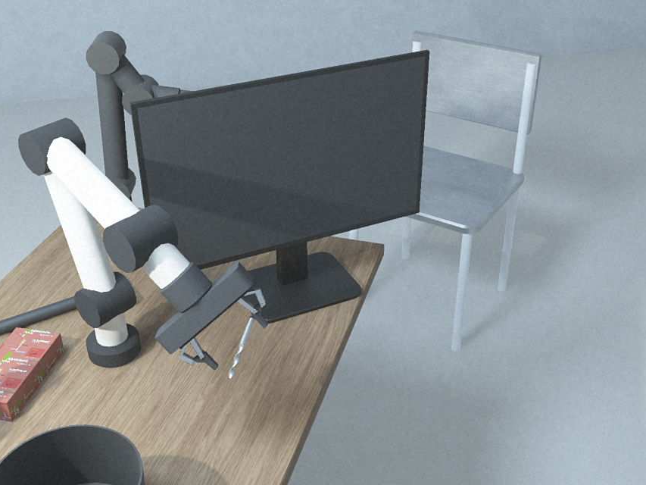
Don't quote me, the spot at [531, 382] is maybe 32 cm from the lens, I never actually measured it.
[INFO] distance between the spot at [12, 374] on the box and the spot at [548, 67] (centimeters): 401
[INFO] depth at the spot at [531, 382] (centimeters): 247
